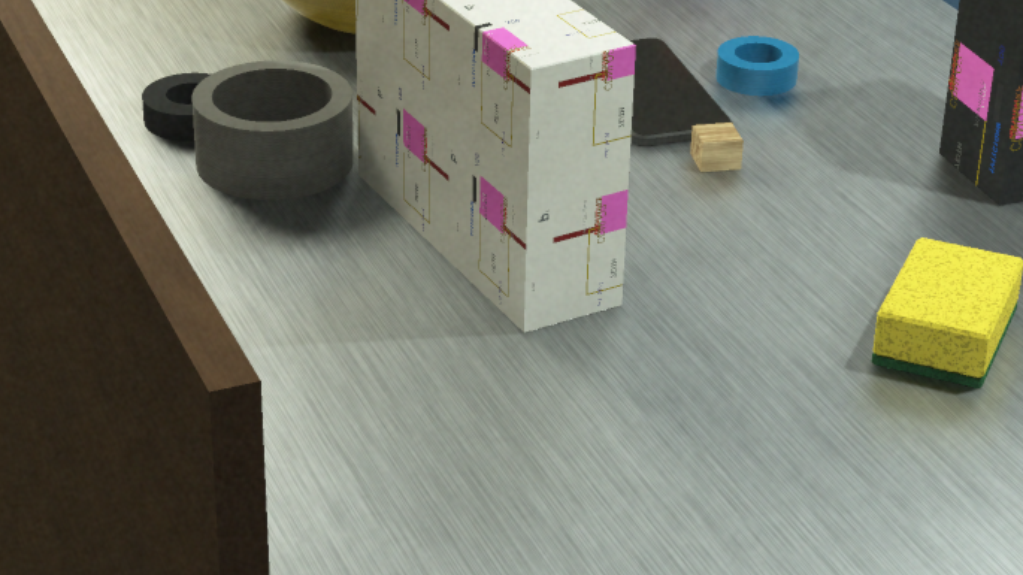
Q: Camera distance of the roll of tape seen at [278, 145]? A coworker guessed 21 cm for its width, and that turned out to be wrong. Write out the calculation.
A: Real size ≈ 9.7 cm
Endpoints: (195, 132), (351, 127)
Size in the image = √((351 - 195)² + (132 - 127)²) = 156 px
Focal length ≈ 2210 px
Distance = focal length × real size / size in the image = 2210 × 9.7 / 156 = 137.4 cm
